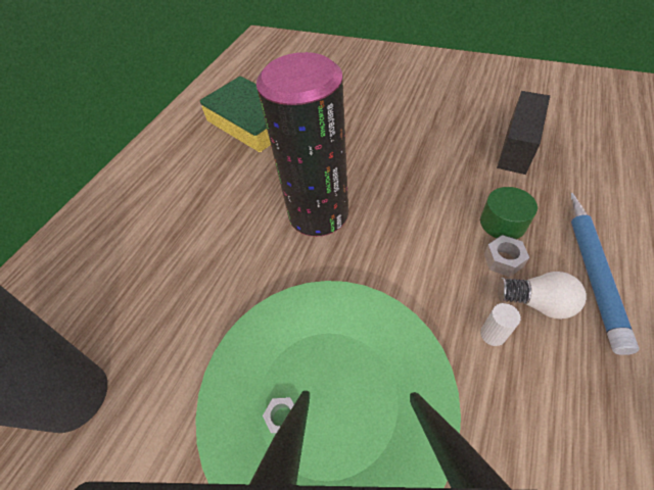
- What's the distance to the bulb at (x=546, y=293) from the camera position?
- ~249 mm
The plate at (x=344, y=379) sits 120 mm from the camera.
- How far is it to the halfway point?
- 60 mm
